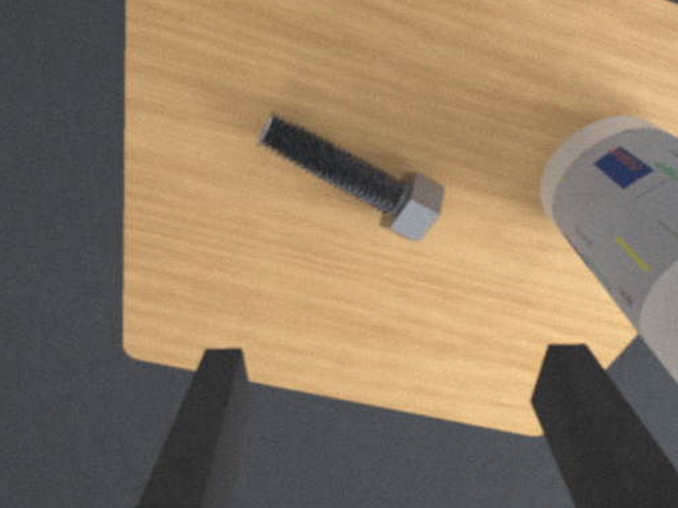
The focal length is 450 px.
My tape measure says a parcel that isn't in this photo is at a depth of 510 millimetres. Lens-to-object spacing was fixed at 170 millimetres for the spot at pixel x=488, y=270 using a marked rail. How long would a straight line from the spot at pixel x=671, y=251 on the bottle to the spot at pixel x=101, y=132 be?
~156 millimetres.

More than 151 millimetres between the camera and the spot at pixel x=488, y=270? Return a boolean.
True

